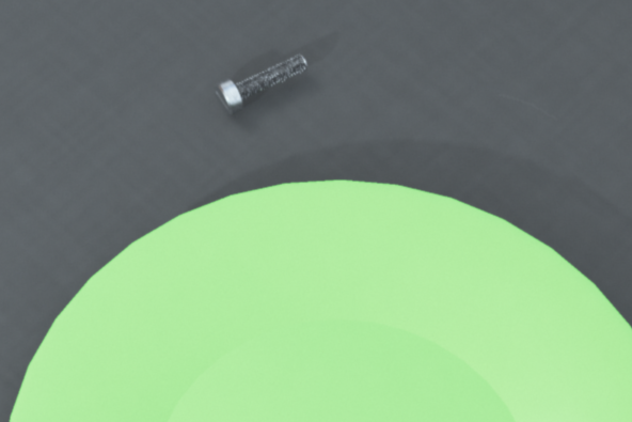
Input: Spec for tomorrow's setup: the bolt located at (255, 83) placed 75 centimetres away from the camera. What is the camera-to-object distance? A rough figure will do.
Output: around 84 centimetres
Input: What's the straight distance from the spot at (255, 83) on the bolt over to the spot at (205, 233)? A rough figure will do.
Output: around 6 centimetres
